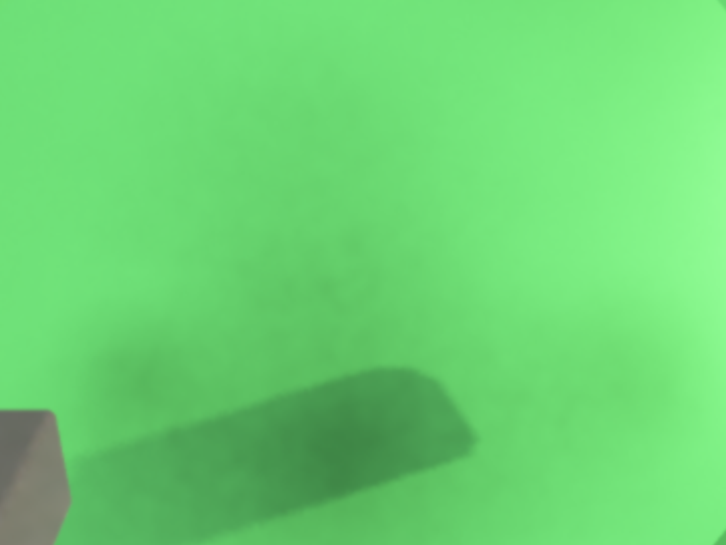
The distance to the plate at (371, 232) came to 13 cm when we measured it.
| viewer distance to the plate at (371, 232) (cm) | 13 |
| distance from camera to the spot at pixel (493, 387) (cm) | 13 |
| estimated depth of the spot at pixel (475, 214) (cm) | 13 |
